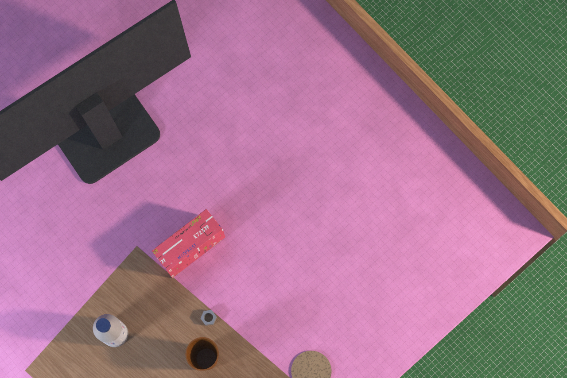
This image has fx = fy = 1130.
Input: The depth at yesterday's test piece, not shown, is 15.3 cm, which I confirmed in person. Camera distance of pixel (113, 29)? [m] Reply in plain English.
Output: Close to 2.79 metres.
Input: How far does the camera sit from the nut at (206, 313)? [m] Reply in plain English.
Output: Its depth is about 2.59 metres.
